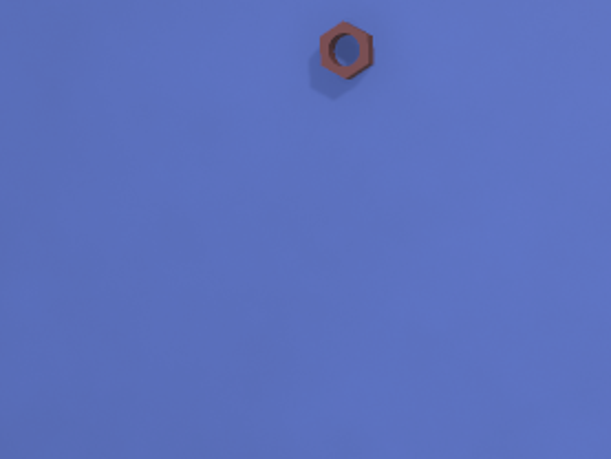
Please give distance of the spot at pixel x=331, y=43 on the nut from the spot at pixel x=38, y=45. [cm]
8.6

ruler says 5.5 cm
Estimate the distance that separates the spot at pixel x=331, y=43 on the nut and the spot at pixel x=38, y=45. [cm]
5.5

